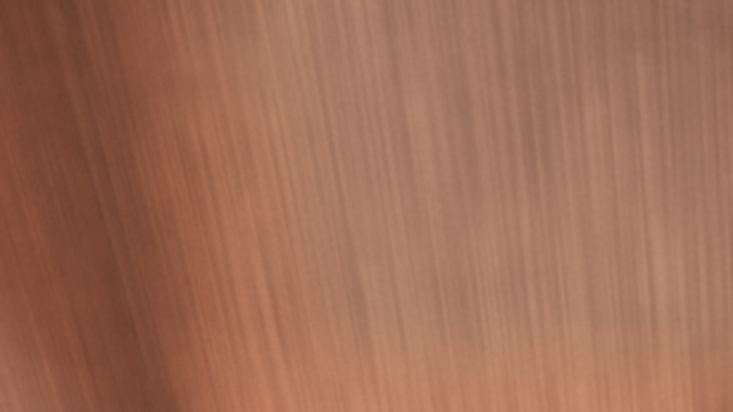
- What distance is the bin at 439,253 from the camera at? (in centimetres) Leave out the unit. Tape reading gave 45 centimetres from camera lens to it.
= 45
